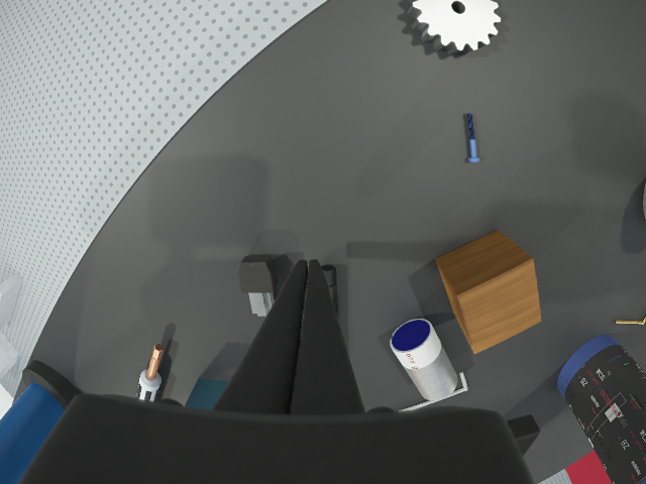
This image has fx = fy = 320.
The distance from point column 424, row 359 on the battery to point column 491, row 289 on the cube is 5.6 centimetres.
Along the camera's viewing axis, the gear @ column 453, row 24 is 10.7 centimetres out.
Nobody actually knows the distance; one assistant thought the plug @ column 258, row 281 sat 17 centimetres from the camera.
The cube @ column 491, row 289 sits 12.4 centimetres from the camera.
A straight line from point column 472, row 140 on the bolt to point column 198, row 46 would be 114.4 centimetres long.
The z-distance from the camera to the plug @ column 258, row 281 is 15.9 centimetres.
